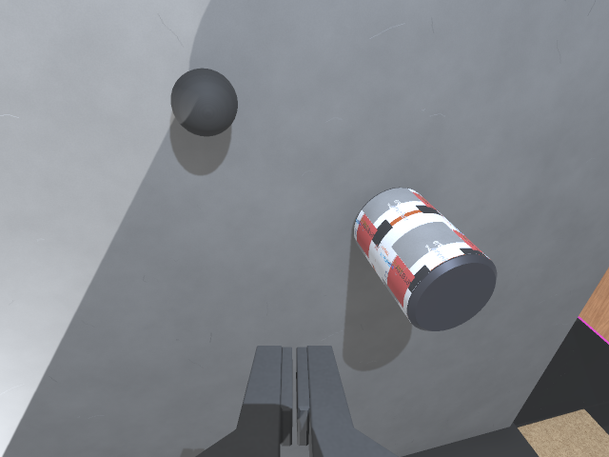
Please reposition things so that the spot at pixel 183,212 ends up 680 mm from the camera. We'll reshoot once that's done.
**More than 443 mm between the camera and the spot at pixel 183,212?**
no

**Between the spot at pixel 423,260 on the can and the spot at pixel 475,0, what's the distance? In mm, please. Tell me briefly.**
About 192 mm apart.

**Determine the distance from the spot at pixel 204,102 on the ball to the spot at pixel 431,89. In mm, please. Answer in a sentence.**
It comes to 184 mm.

